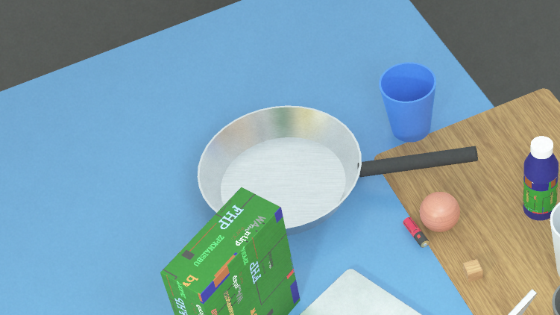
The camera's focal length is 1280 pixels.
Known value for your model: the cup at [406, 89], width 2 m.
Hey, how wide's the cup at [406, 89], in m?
2 m can't be right. It looks like about 0.07 m.
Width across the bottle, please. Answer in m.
around 0.05 m
